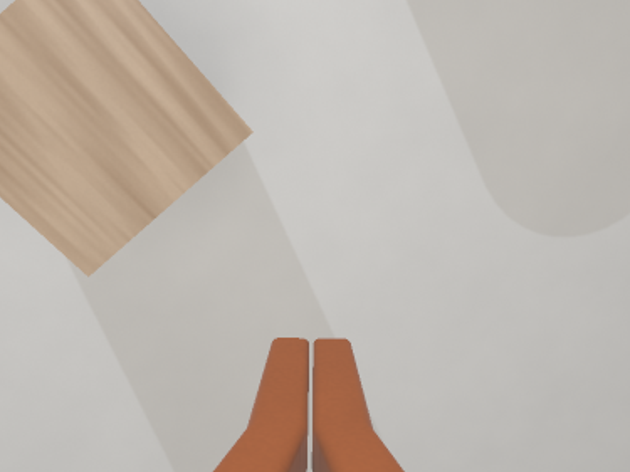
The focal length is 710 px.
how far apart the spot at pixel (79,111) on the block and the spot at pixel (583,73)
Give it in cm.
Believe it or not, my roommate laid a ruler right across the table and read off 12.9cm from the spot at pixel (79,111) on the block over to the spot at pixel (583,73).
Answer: 12.9
